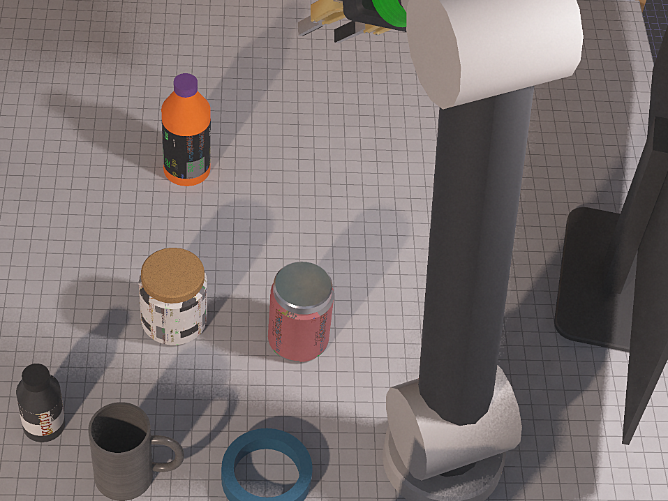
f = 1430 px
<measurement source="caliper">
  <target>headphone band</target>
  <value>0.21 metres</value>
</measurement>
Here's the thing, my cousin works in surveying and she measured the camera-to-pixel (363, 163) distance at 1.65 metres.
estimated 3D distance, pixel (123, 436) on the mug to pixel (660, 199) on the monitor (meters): 0.57
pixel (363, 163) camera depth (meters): 1.65
